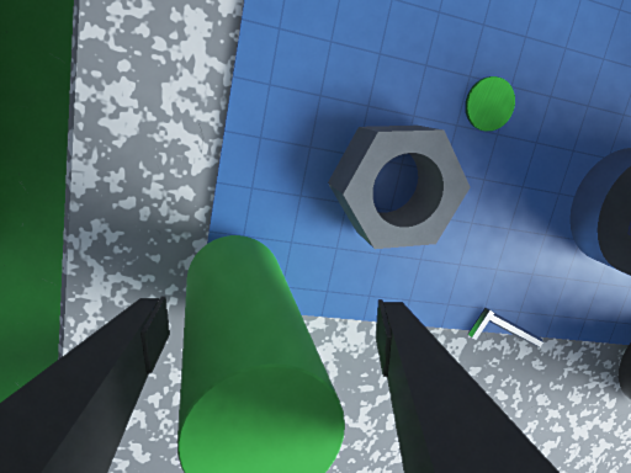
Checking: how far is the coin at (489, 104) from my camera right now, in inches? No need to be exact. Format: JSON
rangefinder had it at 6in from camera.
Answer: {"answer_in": 6}
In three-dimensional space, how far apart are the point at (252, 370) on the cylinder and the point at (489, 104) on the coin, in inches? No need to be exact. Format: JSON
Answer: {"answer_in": 5}
